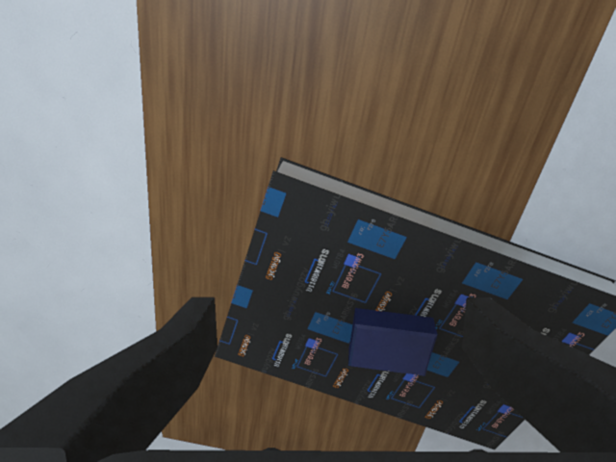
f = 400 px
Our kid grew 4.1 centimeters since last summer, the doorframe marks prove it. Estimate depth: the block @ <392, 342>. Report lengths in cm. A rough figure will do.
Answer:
23 centimeters
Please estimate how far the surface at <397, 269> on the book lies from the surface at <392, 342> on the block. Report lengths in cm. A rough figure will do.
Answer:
4 centimeters
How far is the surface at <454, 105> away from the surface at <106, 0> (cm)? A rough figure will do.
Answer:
18 centimeters
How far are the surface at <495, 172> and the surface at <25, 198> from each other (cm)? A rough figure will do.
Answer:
29 centimeters
